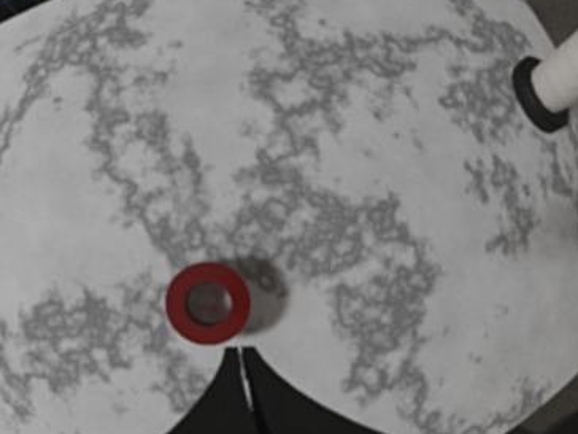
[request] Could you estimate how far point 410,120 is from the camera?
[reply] ~27.6 centimeters
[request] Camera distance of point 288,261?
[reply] ~24.5 centimeters
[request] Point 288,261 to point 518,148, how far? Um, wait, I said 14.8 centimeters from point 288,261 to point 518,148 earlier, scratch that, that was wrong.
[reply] ~26.7 centimeters
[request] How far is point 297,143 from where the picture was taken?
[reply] ~25.9 centimeters
